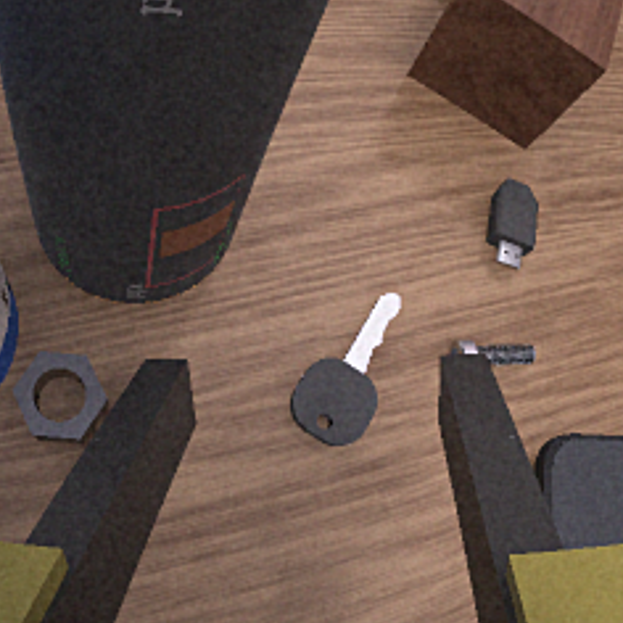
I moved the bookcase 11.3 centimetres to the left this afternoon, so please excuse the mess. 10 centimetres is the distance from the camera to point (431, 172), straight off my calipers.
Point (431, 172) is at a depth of 10 centimetres.
